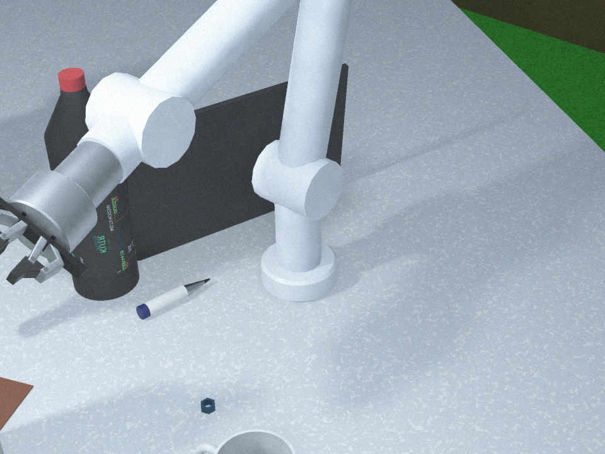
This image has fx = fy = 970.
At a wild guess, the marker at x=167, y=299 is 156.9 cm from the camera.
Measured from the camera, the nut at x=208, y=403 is 112.8 cm away.
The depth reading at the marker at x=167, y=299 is 125.6 cm.
